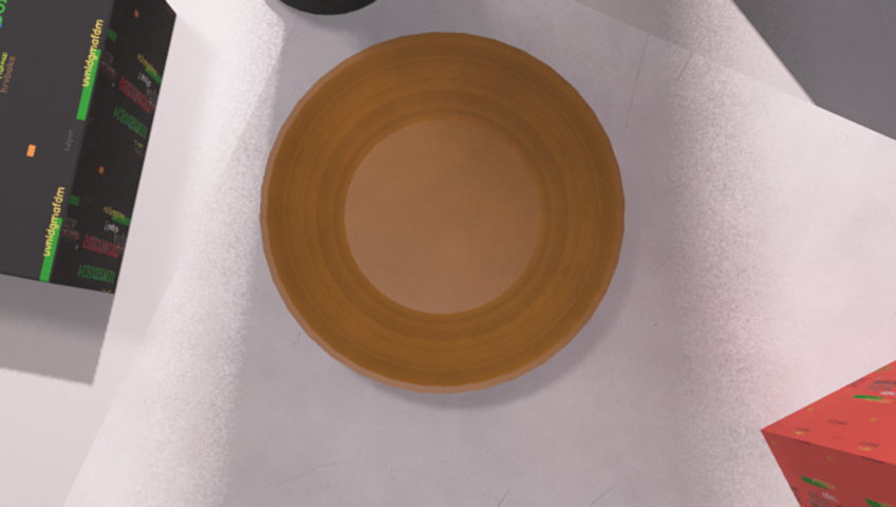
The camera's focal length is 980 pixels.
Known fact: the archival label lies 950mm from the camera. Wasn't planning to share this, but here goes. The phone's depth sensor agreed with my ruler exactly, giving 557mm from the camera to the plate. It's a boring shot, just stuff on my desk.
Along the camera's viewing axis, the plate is 557mm out.
